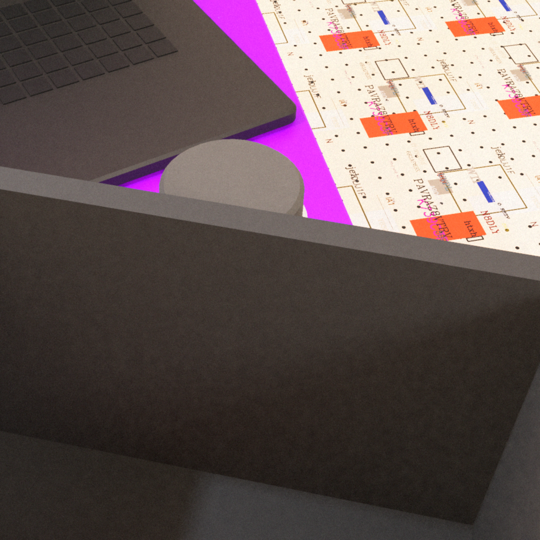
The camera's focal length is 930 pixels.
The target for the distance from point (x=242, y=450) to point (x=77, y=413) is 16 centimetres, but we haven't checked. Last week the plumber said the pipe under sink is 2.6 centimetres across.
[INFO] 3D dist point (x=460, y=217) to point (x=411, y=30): 53.1 centimetres.
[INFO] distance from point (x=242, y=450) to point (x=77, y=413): 7.8 centimetres.
